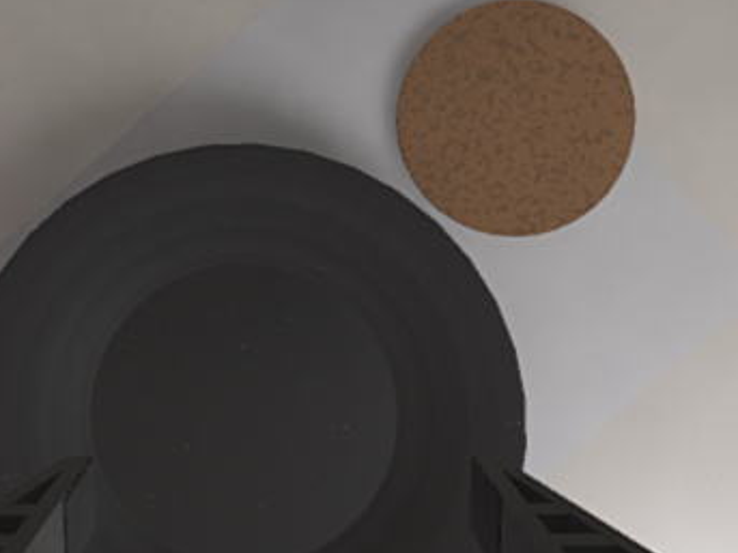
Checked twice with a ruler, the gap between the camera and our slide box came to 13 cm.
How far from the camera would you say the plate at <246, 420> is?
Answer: The plate at <246, 420> sits about 29.8 cm away.
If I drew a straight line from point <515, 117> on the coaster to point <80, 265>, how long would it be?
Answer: 19.2 cm
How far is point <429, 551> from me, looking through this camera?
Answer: I'd say 29.9 cm.
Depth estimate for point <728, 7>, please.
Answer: Depth: 30.7 cm.
